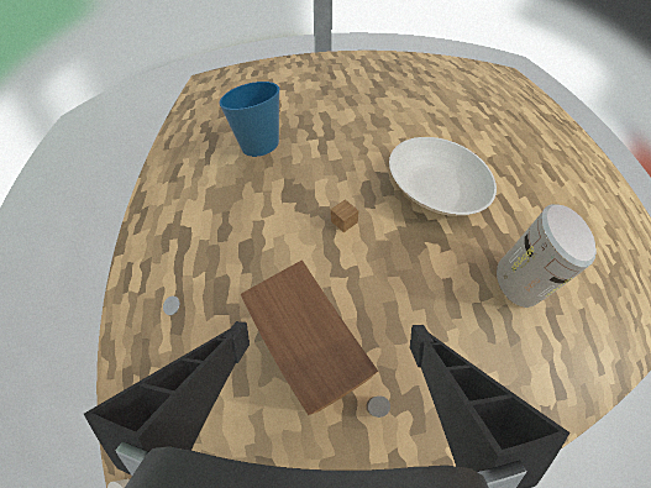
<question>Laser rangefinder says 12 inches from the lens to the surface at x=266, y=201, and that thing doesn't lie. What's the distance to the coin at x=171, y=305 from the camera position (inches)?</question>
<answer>around 9.5 inches</answer>
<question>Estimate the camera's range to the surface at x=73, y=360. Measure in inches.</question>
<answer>around 34.4 inches</answer>
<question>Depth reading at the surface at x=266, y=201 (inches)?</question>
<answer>12 inches</answer>
